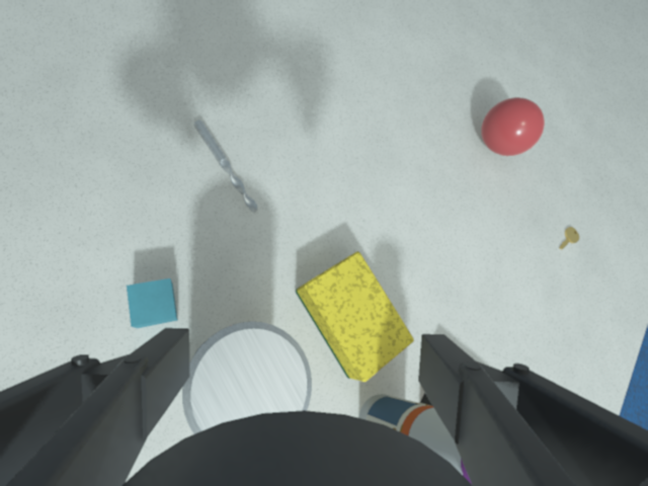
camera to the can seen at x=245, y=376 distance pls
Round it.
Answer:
Approx. 18 centimeters
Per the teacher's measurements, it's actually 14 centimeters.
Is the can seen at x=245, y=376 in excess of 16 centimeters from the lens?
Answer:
Nope
